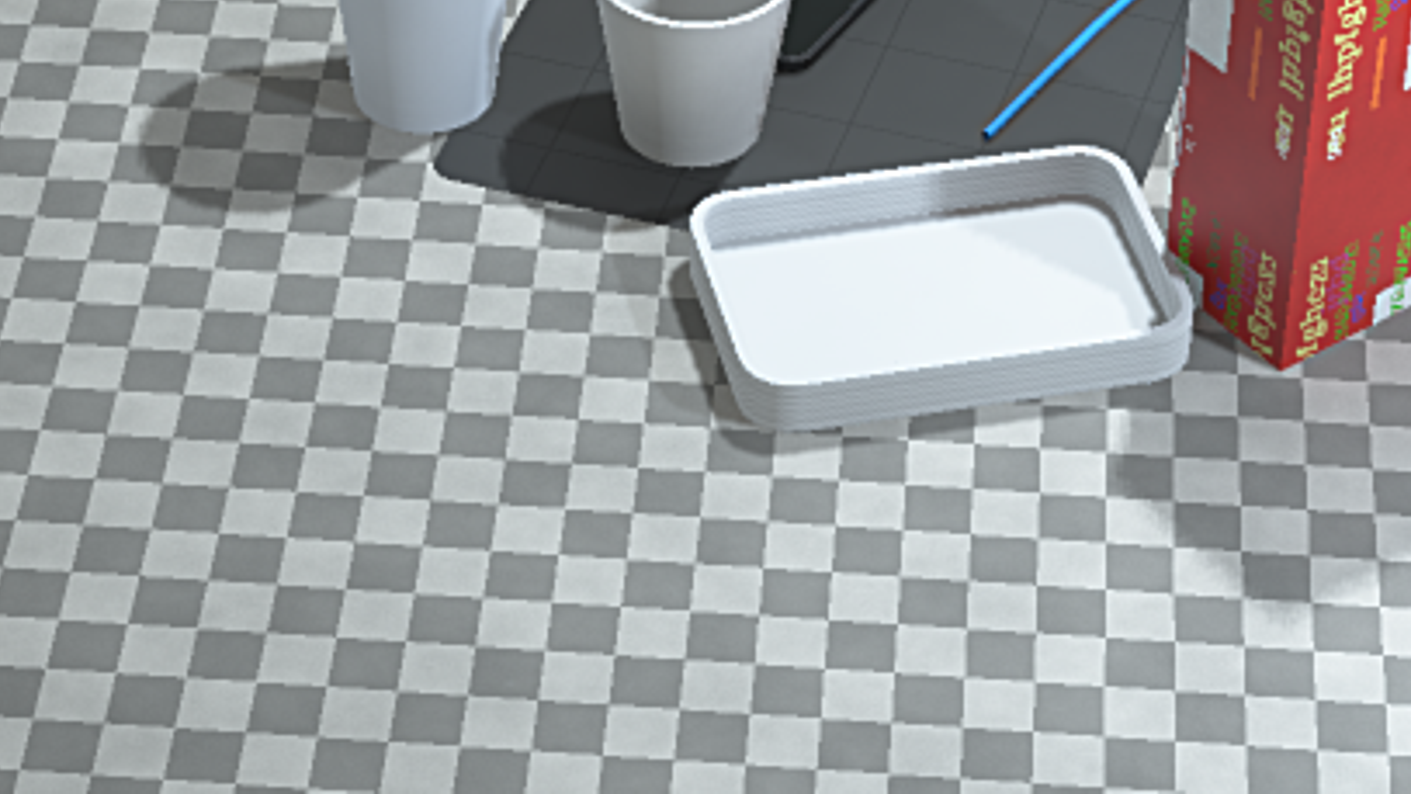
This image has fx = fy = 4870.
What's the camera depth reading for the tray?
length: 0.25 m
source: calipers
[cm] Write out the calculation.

Real size ≈ 25.0 cm (from the question)
Edges: (708, 319), (1171, 253)
Size in pixels = sqrt((1171 - 708)^2 + (319 - 253)^2) = 468 px
Distance = focal length * real size / size in pixels = 4870 * 25.0 / 468 = 260.1 cm
